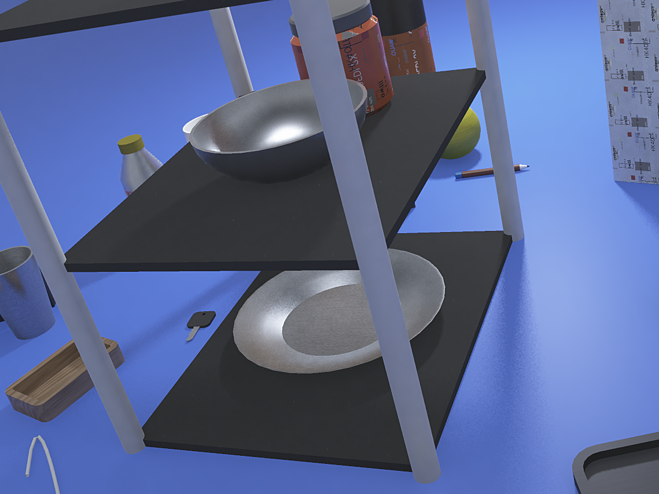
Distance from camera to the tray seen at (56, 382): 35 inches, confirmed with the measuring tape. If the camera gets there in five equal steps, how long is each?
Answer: 7 inches
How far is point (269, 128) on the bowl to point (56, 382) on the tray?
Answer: approximately 13.7 inches
